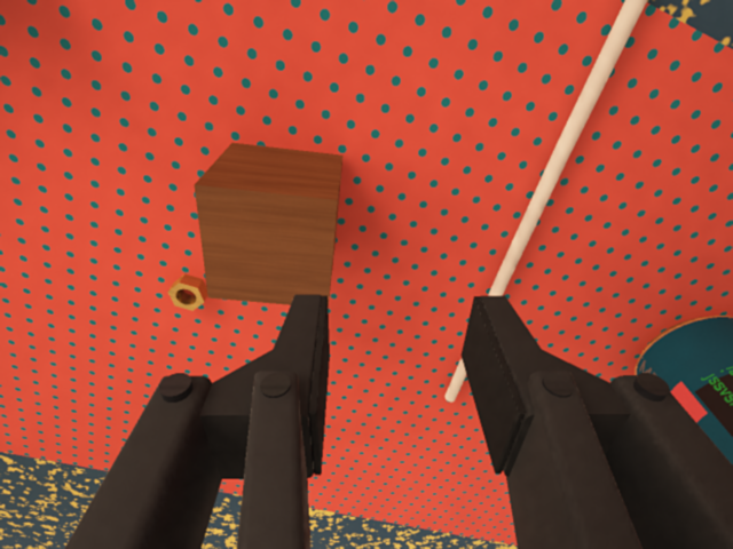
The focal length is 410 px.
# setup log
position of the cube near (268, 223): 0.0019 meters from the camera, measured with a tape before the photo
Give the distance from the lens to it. That 0.0019 meters doesn't fit this picture. I'd estimate 0.115 meters.
